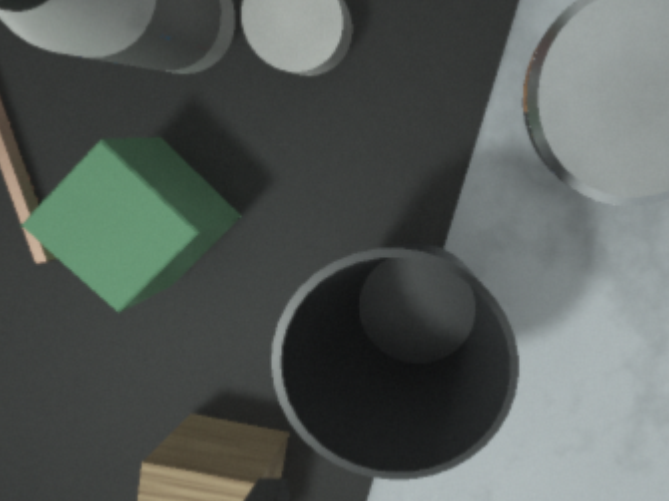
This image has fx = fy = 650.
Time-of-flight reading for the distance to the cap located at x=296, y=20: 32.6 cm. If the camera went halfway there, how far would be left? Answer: 16.3 cm.
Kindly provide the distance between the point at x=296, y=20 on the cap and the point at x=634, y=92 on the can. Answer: 16.1 cm.
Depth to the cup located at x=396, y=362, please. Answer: 36.3 cm.
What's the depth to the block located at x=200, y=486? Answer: 34.7 cm.
